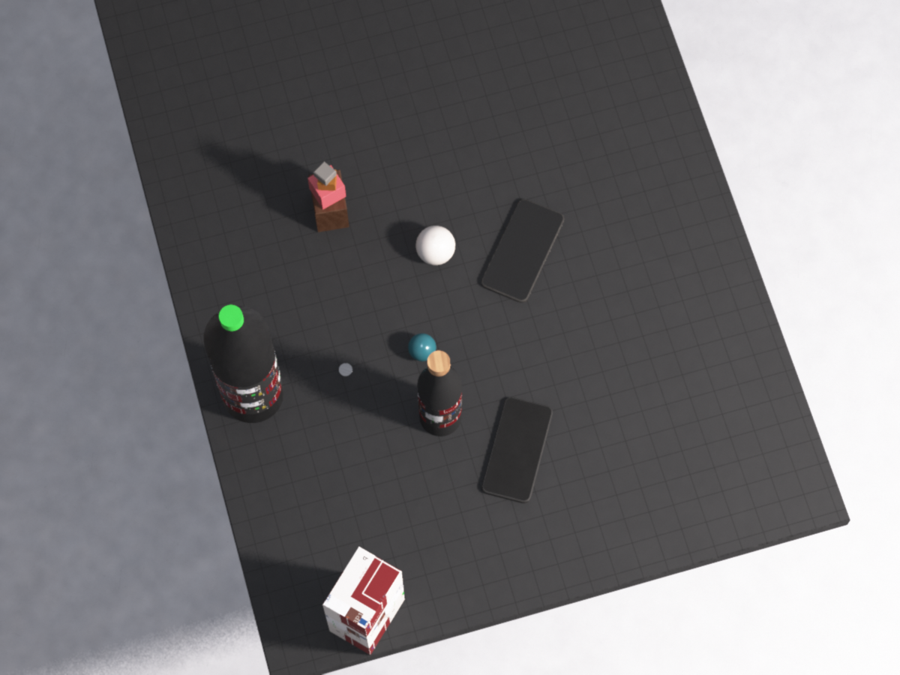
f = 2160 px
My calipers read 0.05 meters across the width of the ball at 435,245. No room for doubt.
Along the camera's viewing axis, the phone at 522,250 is 2.85 meters out.
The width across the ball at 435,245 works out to 0.05 meters.
